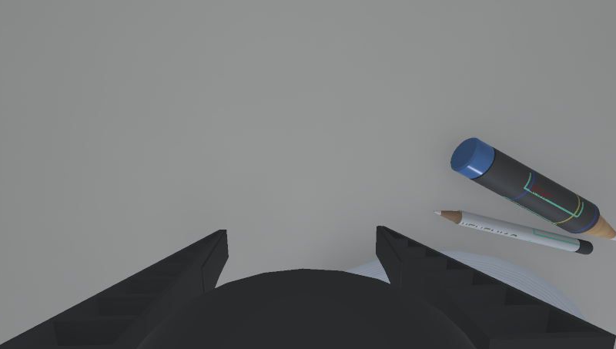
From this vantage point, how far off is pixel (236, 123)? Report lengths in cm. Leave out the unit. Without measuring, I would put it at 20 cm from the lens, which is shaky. 15.1
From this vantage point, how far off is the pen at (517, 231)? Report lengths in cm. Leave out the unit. 16.3
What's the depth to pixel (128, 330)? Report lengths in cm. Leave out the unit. 6.6
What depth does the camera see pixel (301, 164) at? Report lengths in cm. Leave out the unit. 15.7
